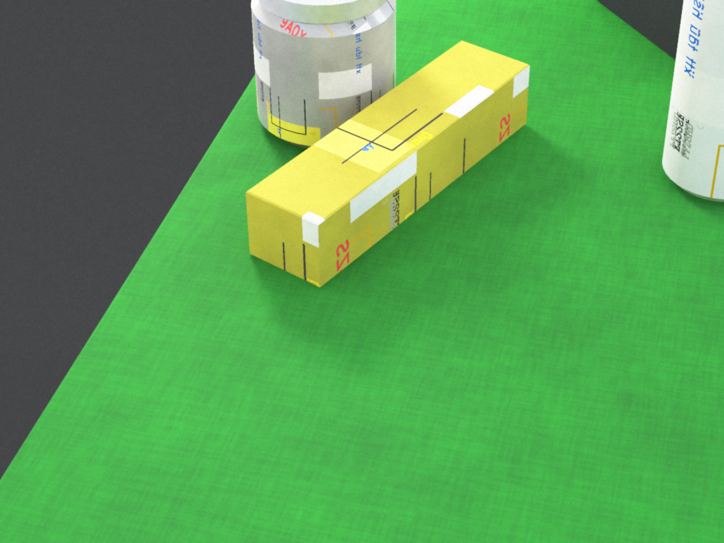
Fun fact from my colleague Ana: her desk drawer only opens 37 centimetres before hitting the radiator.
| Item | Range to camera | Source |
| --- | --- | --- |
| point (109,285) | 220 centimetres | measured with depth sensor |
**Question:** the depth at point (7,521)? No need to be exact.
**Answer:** That's 63 centimetres.

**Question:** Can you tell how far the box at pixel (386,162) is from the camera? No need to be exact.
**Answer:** 76 centimetres.

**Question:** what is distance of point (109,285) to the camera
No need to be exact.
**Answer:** It's 220 centimetres.

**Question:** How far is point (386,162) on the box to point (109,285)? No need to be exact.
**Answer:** Straight line: 149 centimetres.

